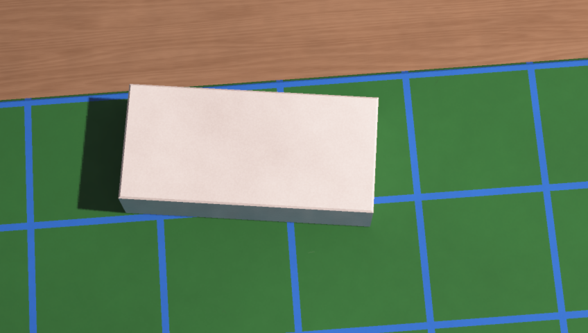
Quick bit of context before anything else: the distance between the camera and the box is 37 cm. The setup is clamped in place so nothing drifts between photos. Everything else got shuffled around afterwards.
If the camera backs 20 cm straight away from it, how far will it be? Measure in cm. 57 cm
